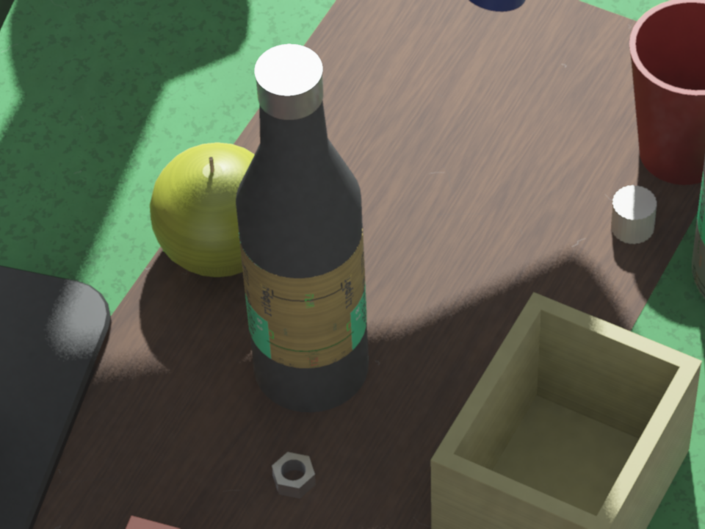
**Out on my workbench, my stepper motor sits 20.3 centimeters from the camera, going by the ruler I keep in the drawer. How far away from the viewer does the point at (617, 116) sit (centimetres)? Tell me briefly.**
The point at (617, 116) is at a depth of 140.5 centimeters.

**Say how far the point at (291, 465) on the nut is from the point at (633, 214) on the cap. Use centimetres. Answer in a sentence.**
The vector from the point at (291, 465) on the nut to the point at (633, 214) on the cap has a length of 23.1 centimeters.

